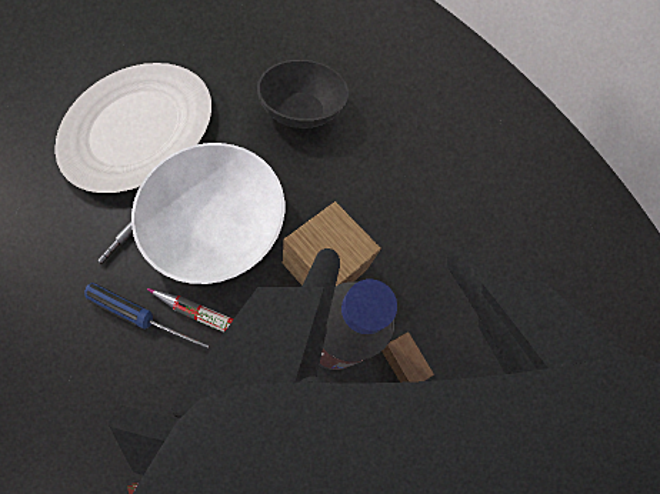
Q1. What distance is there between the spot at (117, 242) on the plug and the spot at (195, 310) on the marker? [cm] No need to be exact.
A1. approximately 11 cm

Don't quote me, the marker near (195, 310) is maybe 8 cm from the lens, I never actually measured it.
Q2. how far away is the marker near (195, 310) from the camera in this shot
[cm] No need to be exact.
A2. approximately 31 cm

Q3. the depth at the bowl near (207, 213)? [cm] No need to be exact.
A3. approximately 36 cm

